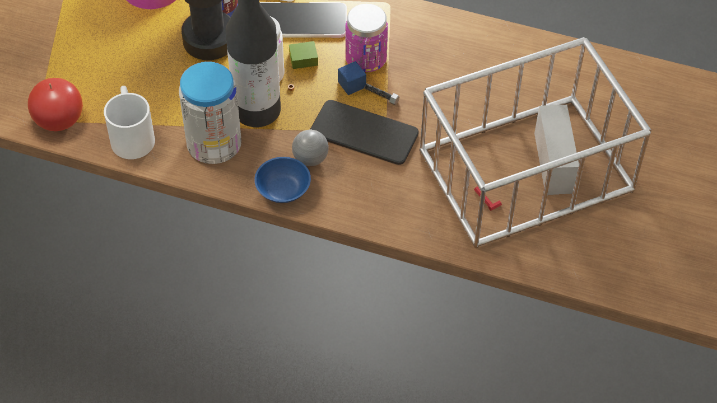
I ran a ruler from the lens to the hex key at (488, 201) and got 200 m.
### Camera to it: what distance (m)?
I think there's been a mix-up: it looks like 2.13 m, not 200 m.

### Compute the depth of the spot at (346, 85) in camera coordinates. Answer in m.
2.25 m

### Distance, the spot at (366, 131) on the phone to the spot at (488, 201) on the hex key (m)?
0.23 m

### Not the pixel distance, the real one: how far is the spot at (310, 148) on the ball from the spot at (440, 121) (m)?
0.21 m

